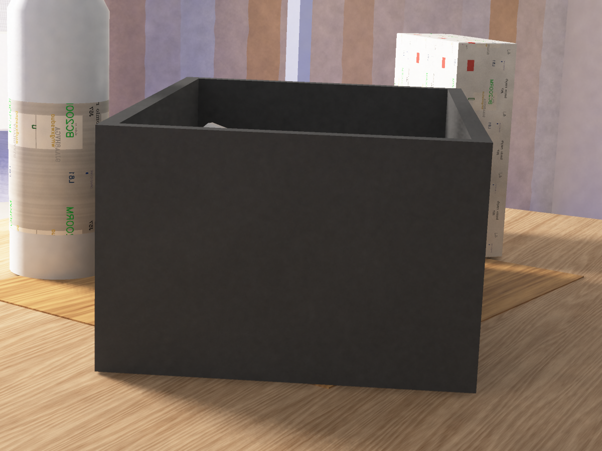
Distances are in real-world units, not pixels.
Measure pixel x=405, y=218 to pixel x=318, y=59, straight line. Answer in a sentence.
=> Going straight from pixel x=405, y=218 to pixel x=318, y=59 covers 4075 millimeters.
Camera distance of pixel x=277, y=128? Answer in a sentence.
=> The range from the camera to pixel x=277, y=128 is 1188 millimeters.
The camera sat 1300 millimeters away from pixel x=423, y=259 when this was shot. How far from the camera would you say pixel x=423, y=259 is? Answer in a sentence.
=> Relative to the camera, pixel x=423, y=259 sits at a depth of 1300 millimeters.
